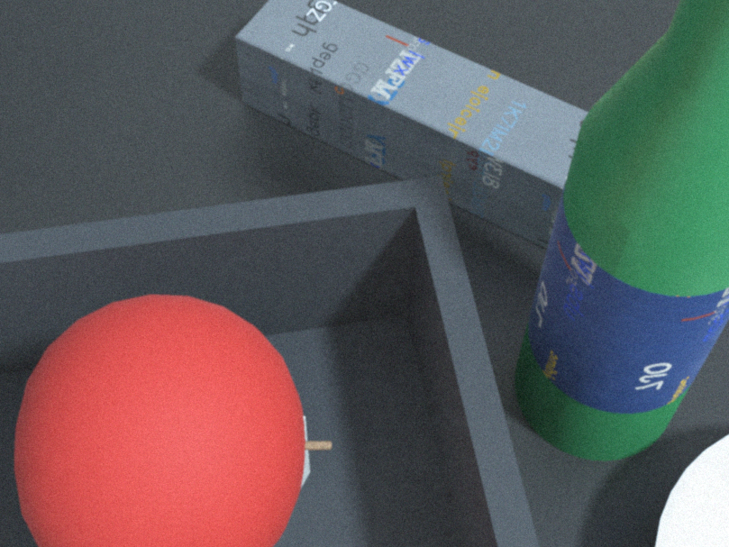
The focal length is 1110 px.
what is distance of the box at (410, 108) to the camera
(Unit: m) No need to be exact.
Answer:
0.43m.
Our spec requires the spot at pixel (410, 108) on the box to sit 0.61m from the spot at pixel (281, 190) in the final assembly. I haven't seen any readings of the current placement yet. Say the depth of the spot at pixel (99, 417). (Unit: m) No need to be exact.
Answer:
0.27m.
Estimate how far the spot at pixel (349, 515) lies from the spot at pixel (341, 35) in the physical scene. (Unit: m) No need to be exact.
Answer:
0.19m.
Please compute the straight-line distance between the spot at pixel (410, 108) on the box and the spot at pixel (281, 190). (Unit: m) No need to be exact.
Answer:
0.07m.
